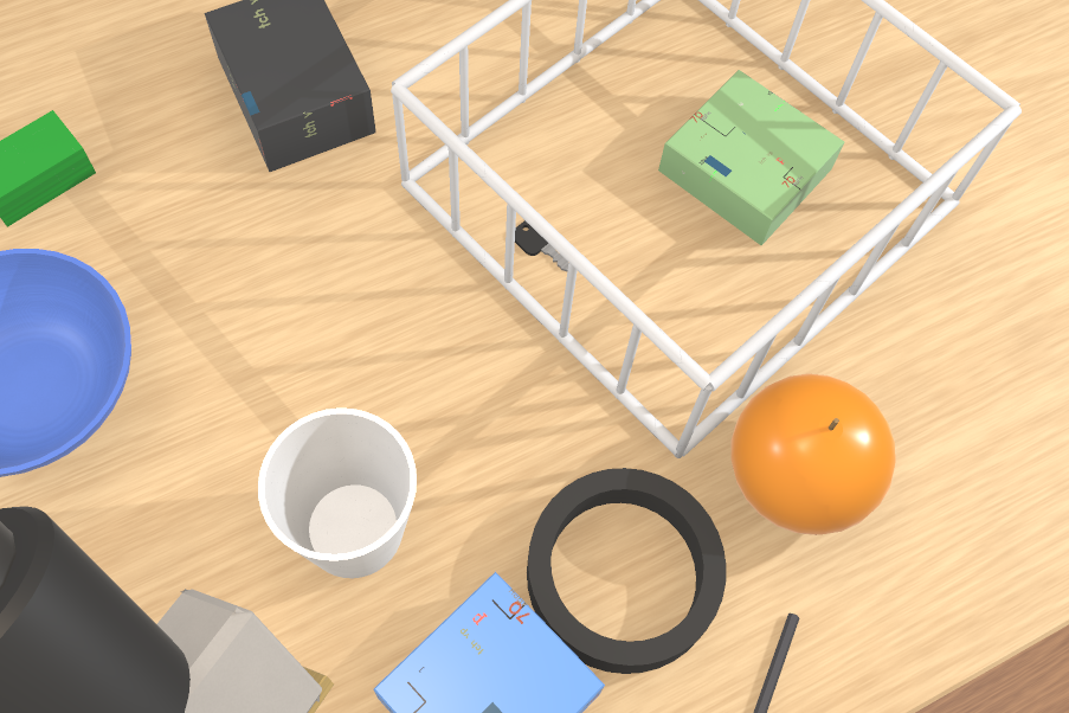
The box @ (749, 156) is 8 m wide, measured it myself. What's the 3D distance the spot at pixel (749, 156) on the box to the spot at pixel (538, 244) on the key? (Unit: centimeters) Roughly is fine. 13 centimeters.
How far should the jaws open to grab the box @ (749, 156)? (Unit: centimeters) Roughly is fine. Roughly 8 centimeters. The 8 m figure must have the wrong number or unit.
